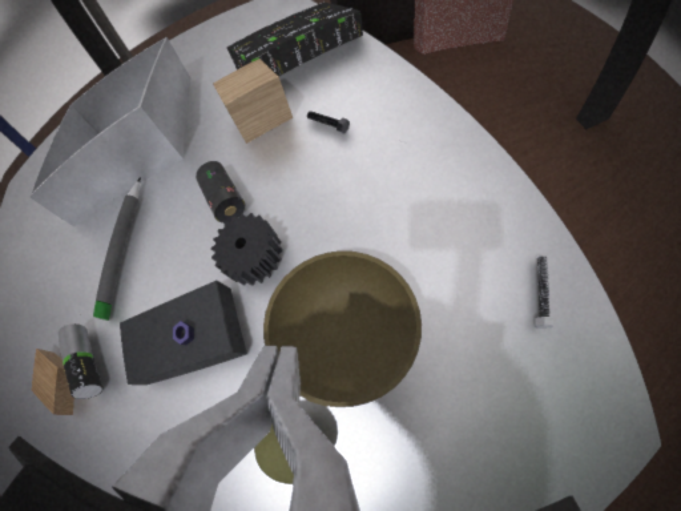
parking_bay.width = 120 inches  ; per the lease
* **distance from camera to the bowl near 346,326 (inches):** 7
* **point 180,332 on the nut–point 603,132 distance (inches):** 77
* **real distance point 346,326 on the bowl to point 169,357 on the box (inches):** 5
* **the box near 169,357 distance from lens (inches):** 6
